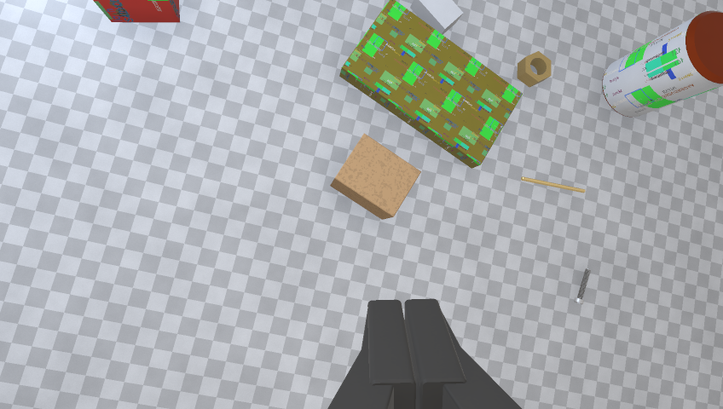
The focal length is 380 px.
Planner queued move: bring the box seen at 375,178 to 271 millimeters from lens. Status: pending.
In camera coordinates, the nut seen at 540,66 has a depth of 447 millimeters.
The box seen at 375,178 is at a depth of 356 millimeters.
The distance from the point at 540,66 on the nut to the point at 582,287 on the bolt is 260 millimeters.
